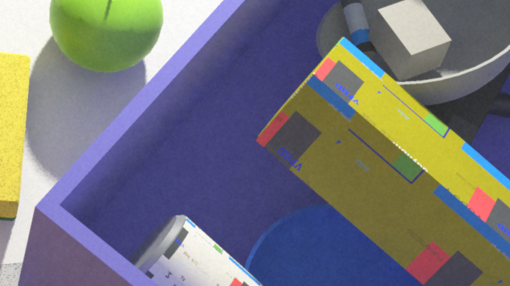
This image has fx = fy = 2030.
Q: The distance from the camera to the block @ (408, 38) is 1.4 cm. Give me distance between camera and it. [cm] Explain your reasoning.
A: 1.4 cm can't be right, so I'll go by the picture.
Real size ≈ 4.7 cm
Edge pixels: (382, 57), (435, 18)
Size in the image = √((435 - 382)² + (57 - 18)²) = 66 px
Distance from the camera = focal length · real size / size in the image = 2030 · 4.7 / 66 = 144.6 cm
